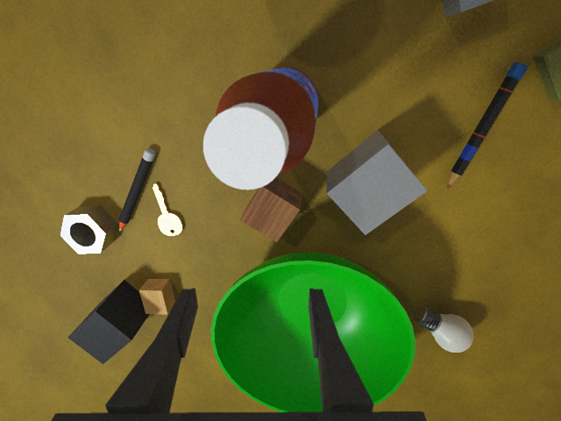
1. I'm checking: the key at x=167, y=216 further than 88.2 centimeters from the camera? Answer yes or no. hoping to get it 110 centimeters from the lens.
no
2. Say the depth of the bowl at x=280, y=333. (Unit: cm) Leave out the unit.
34.5
